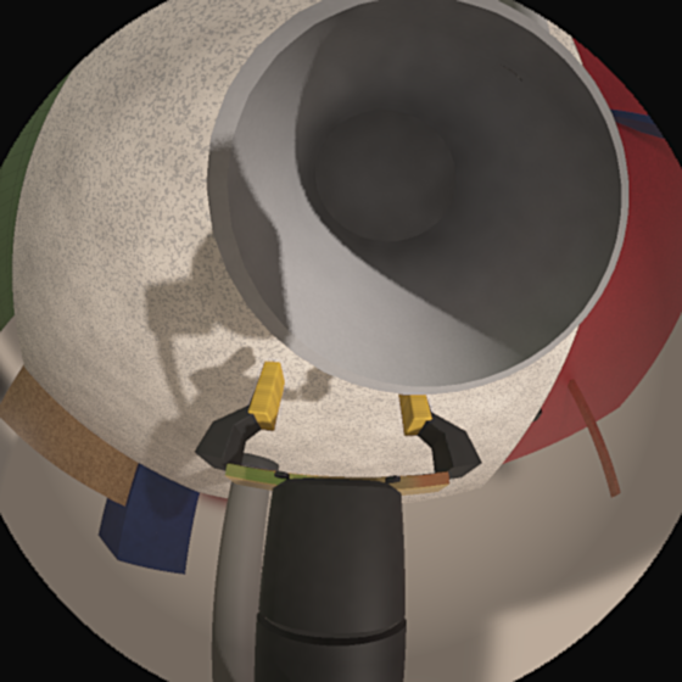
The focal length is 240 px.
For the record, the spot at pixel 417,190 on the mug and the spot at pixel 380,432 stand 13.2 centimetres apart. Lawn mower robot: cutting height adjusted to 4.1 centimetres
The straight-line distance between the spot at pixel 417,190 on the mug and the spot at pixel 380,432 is 13.2 centimetres.
